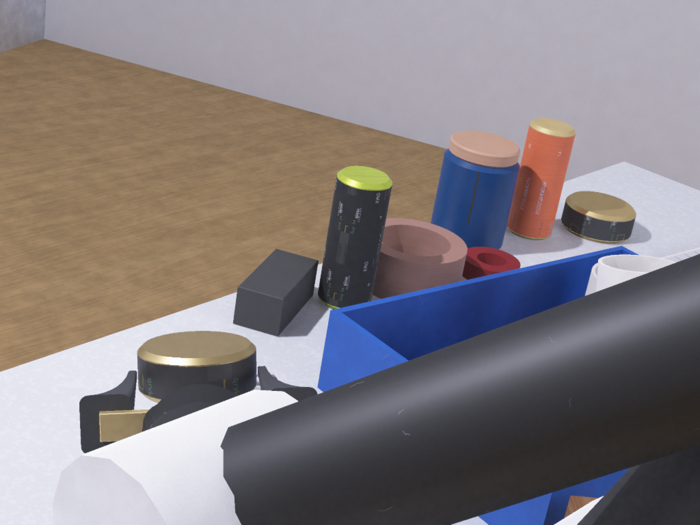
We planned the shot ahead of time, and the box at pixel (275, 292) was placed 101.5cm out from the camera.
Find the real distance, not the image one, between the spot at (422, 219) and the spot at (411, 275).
about 236cm

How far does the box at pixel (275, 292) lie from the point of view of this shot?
101.5cm

